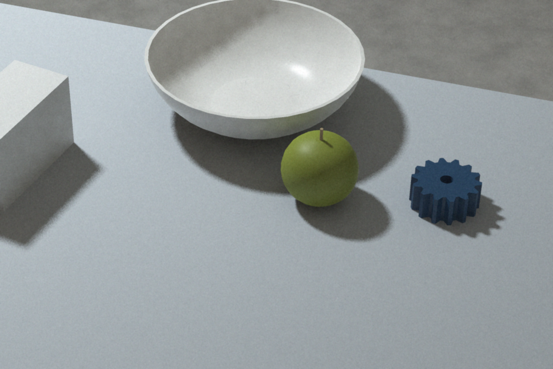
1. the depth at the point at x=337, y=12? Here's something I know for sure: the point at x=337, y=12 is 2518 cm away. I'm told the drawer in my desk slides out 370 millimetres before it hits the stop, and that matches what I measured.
That 2518 cm doesn't fit this picture. I'd estimate 2518 millimetres.
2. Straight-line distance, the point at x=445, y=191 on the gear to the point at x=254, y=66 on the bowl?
Around 244 millimetres.
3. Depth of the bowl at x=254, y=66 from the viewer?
Around 1267 millimetres.
